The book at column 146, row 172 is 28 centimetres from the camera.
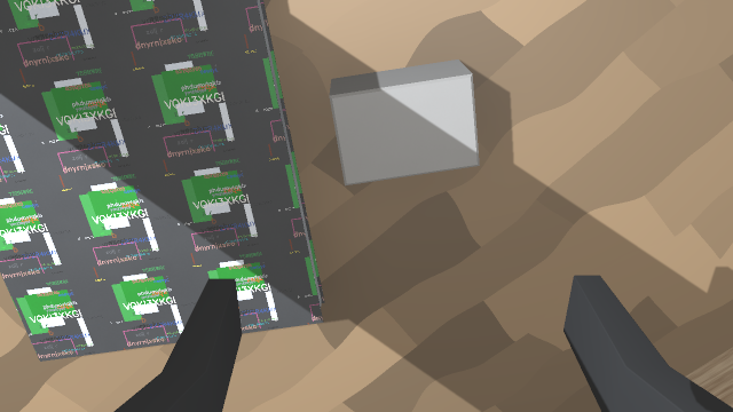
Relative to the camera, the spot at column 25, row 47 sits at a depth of 26 centimetres.
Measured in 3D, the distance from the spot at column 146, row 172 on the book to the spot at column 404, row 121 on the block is 12 centimetres.
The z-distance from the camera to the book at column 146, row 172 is 28 centimetres.
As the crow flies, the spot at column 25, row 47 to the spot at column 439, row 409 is 29 centimetres.
